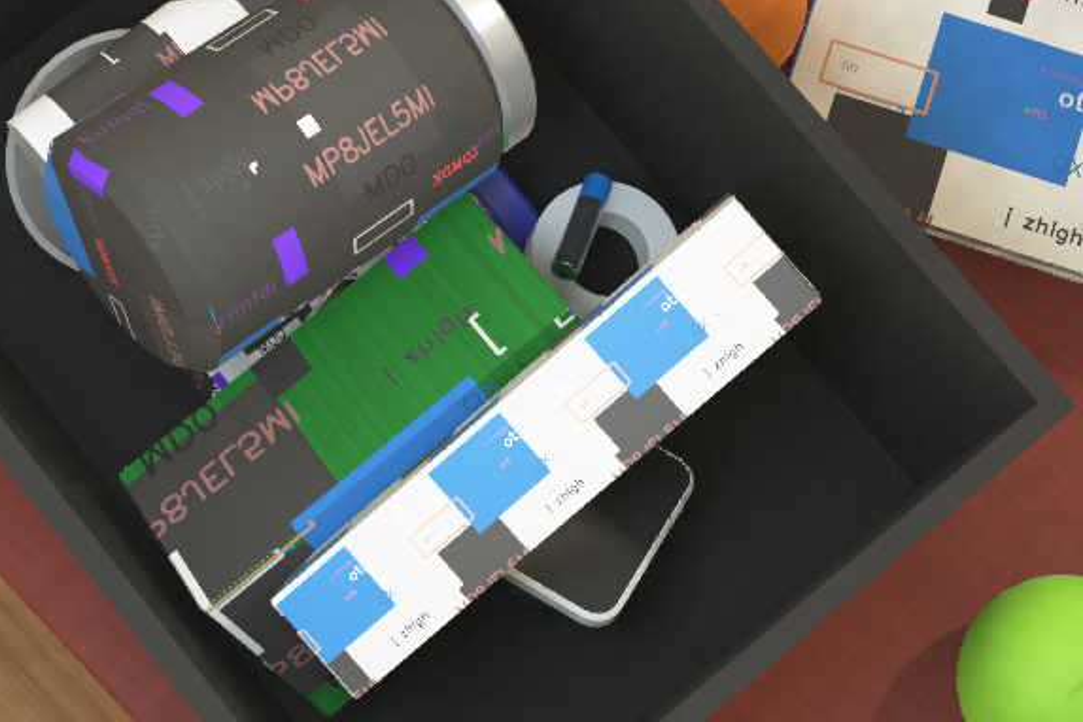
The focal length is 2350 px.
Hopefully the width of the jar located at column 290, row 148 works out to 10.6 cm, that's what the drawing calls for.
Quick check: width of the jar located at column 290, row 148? 8.3 cm
